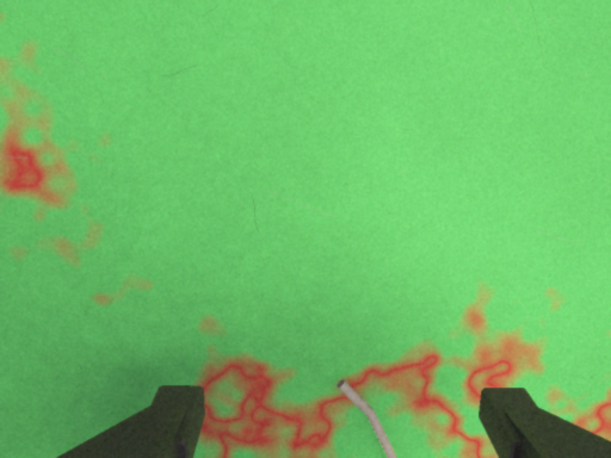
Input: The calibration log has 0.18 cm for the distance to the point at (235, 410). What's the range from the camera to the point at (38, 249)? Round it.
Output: ~0.16 m
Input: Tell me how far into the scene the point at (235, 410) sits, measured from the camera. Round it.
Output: 0.18 cm can't be right. It looks like about 0.18 m.
